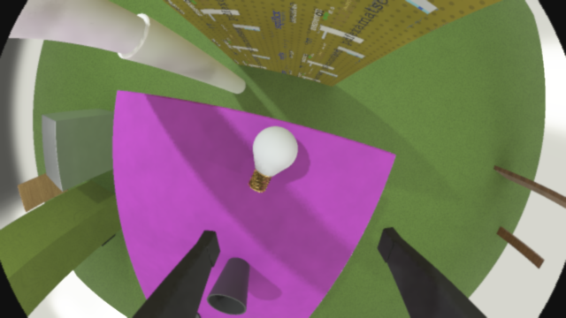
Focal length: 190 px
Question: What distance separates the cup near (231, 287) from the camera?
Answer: Estimated at 9.3 inches.

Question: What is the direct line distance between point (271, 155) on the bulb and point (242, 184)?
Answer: They're about 3.7 inches apart.

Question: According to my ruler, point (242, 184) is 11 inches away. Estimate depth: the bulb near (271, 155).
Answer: 8.3 inches from the camera.

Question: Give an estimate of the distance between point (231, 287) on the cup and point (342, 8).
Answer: Straight line: 19.7 inches.

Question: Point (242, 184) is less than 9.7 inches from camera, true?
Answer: No

